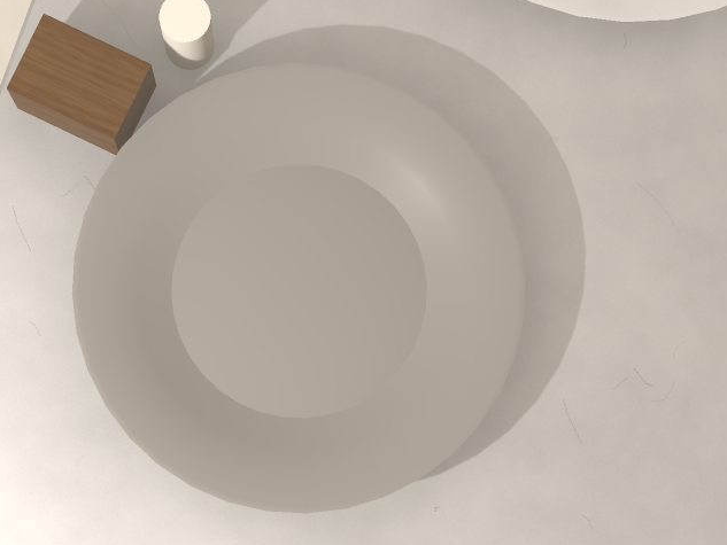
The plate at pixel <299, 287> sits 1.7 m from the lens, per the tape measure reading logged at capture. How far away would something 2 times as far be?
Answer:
3.4 m
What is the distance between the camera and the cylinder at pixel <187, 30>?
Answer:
1.6 m
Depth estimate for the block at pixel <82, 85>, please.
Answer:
1.6 m
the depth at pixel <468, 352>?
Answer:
1.7 m
